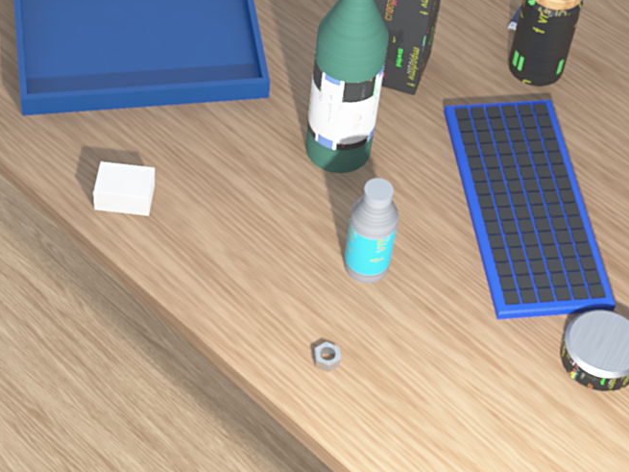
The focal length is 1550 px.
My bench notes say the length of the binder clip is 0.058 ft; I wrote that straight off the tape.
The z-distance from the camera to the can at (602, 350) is 5.3 ft.
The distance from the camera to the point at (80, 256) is 8.1 ft.
